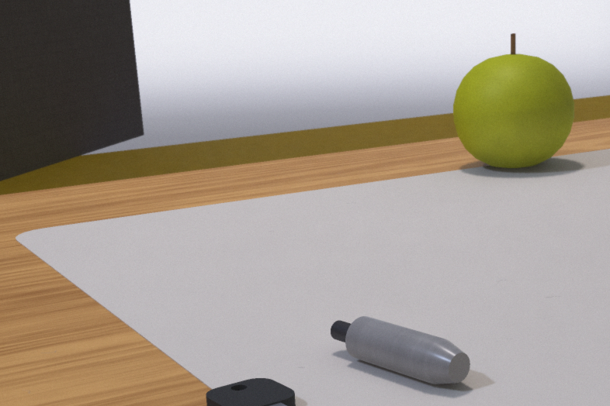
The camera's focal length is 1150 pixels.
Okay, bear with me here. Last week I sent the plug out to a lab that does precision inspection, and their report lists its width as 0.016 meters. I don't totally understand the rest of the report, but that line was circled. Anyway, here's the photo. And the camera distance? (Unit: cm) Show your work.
Physical size ≈ 1.6 cm (given)
Edges: (392, 370), (407, 328)
Size in pixels = sqrt((407 - 392)^2 + (370 - 328)^2) = 45 px
Depth = focal length * physical size / size in pixels = 1150 * 1.6 / 45 = 40.9 cm
